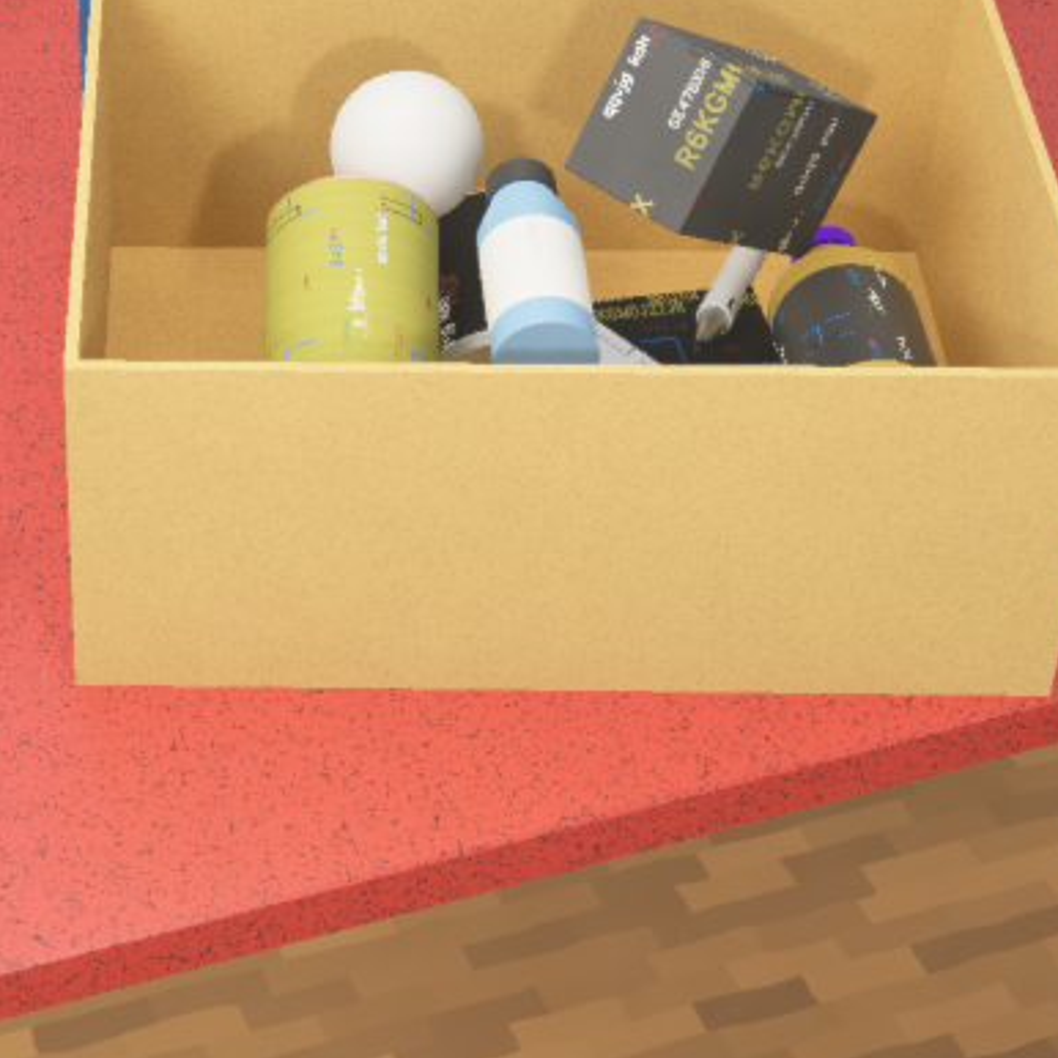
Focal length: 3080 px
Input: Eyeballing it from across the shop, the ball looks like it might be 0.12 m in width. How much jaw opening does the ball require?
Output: 0.06 m
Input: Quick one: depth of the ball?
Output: 1.31 m
